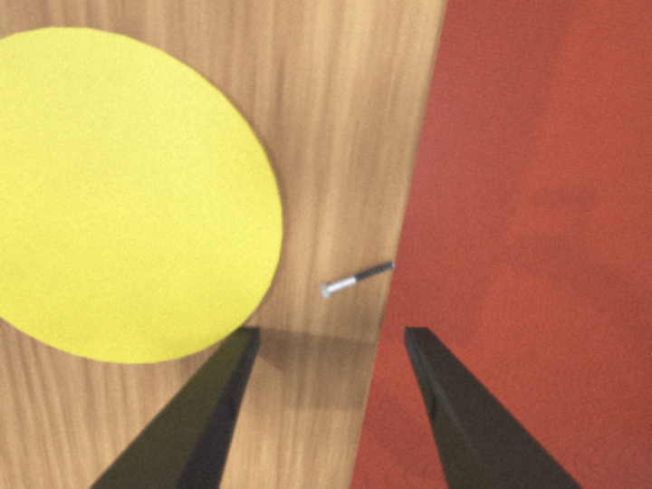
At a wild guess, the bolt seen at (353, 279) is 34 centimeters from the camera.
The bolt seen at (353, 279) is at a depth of 12 centimeters.
